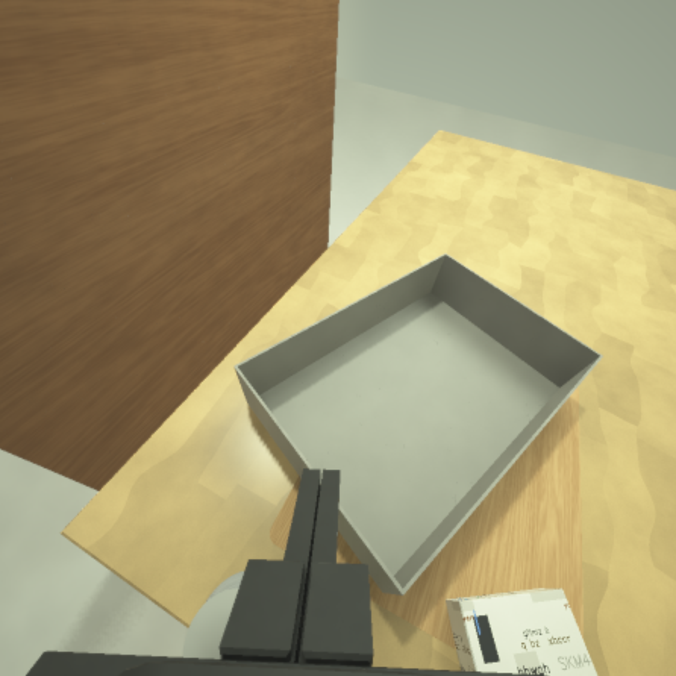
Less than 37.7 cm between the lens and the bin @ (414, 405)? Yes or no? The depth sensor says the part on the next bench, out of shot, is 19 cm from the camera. yes
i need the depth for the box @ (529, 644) 17.1 cm
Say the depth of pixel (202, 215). 64 cm
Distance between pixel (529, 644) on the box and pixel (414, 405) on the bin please 17.8 cm
